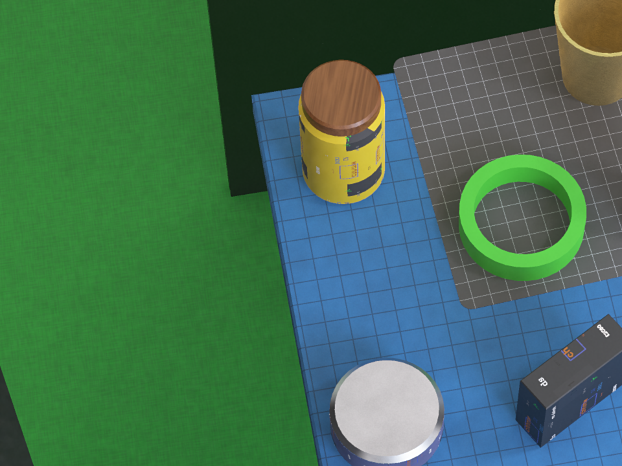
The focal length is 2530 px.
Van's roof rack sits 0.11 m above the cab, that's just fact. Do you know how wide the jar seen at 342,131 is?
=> My estimate is 0.06 m.
